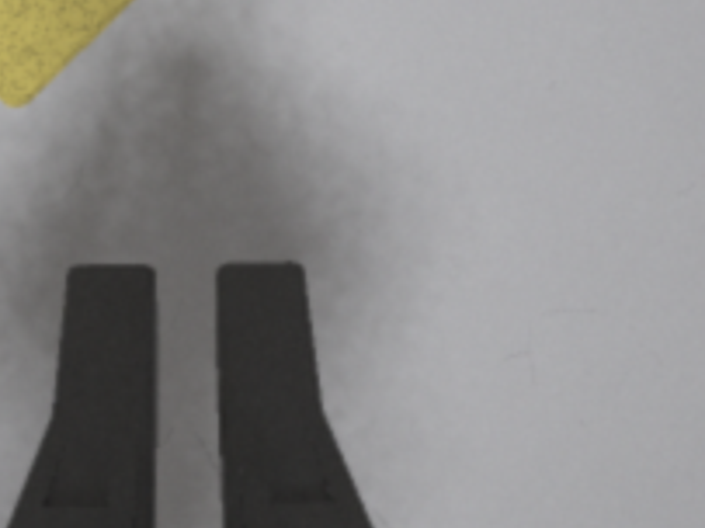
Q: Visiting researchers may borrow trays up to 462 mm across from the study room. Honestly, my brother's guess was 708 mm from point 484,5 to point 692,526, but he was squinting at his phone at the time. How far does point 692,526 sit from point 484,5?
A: 232 mm
